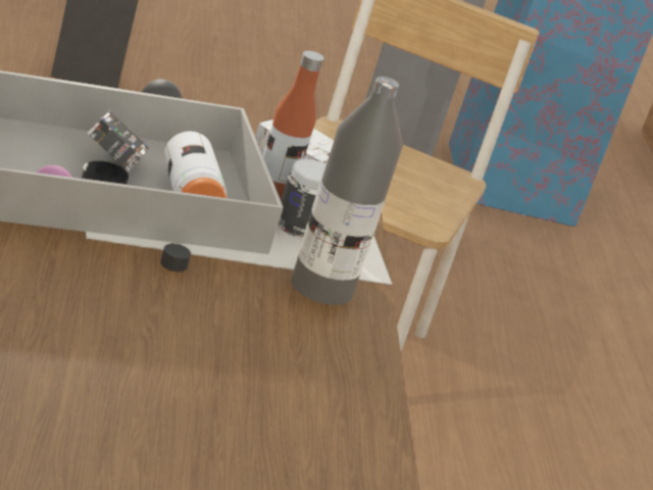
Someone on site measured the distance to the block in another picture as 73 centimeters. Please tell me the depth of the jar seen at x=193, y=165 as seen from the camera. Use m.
2.23
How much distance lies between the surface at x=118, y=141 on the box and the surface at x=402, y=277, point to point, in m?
2.13
